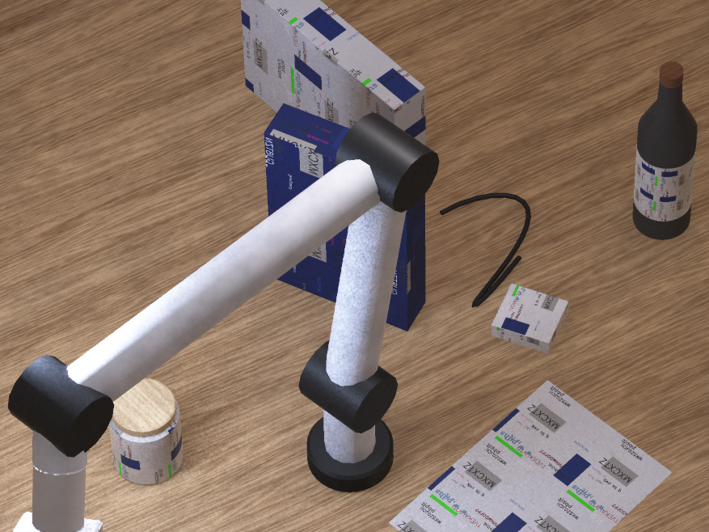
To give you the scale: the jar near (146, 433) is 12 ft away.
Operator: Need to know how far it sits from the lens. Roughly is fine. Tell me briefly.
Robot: Depth: 12 ft.
